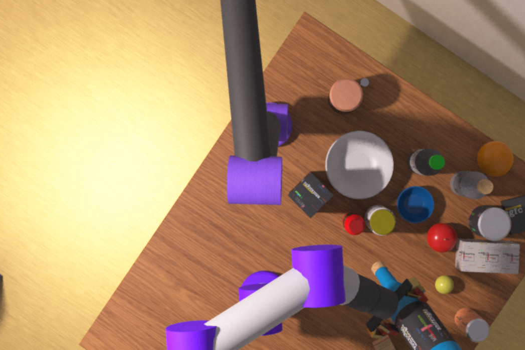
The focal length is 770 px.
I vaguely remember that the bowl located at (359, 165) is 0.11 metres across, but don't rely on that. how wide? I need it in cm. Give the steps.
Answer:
Distance ≈ 179.1 cm
Opposite edges: (325, 164), (393, 164)
Size in pixels = 393 - 325 = 68 px
Physical size = distance · size in pixels / focal length = 179.1 · 68 / 770 = 15.8 cm
